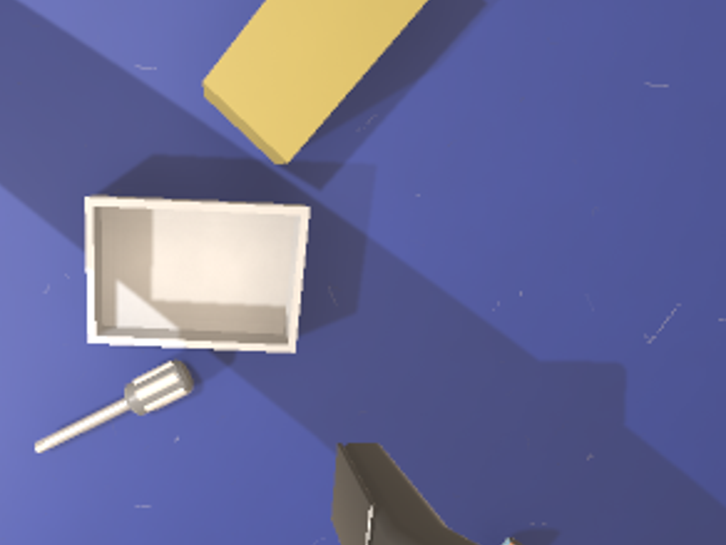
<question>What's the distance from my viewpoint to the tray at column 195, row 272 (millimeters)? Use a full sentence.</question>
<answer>The tray at column 195, row 272 is at a depth of 370 mm.</answer>
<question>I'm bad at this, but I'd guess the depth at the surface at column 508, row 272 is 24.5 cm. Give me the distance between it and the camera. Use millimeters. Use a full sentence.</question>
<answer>The distance from the camera to the surface at column 508, row 272 is 429 mm.</answer>
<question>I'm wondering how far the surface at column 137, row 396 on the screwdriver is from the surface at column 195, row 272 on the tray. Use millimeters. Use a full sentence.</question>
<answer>Measured in 3D, the distance from the surface at column 195, row 272 on the tray to the surface at column 137, row 396 on the screwdriver is 93 mm.</answer>
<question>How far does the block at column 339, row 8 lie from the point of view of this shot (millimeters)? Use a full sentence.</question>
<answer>Seen from the camera, the block at column 339, row 8 lies at a depth of 316 mm.</answer>
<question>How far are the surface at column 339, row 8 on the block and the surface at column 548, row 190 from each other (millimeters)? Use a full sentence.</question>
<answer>The direct distance between the surface at column 339, row 8 on the block and the surface at column 548, row 190 works out to 185 mm.</answer>
